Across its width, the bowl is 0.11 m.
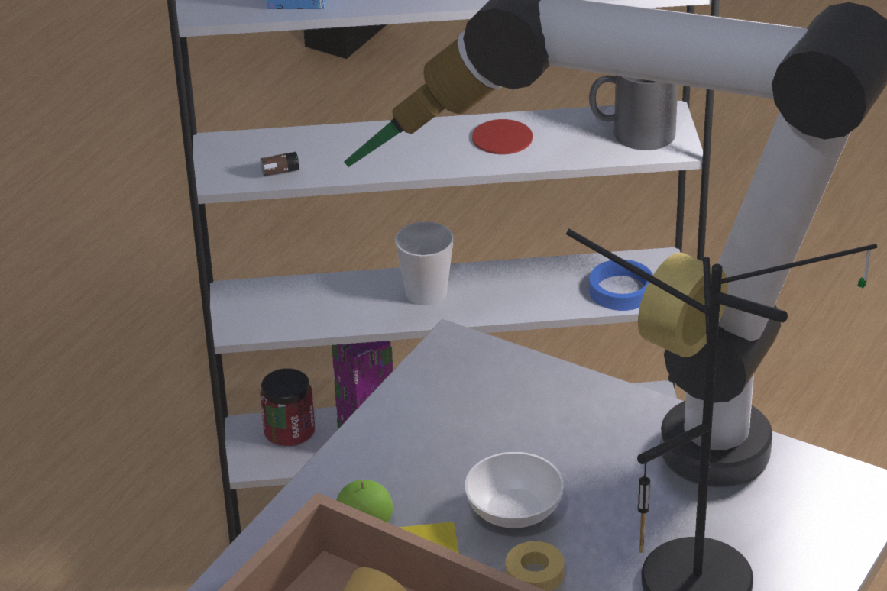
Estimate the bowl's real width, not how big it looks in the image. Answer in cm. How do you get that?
Real size = 11.0 cm (from the question)
So the width is 11.0 cm.
